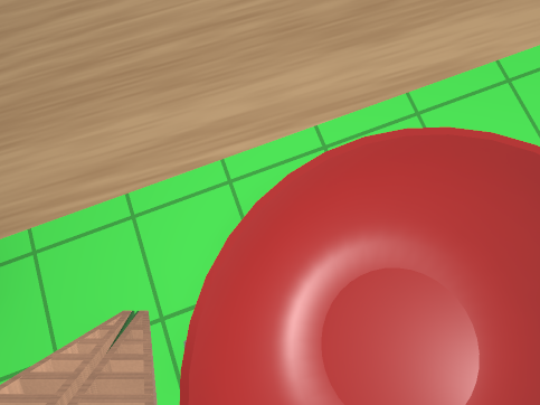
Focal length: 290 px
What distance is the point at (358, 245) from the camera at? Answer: 14.8 centimetres
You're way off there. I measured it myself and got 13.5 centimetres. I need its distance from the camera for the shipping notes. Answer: 13.5 centimetres
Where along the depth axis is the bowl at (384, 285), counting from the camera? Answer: 13.4 centimetres
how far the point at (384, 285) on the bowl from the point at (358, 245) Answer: 2.1 centimetres
